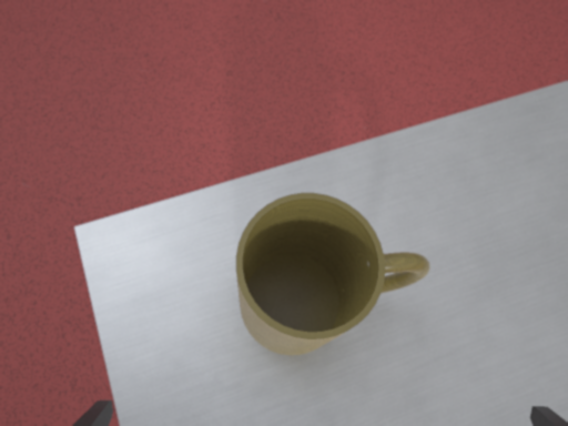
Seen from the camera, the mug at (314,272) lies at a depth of 31.6 cm.
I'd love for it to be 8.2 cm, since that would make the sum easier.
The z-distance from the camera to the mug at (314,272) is 31.6 cm.
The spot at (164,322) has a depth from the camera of 30.2 cm.
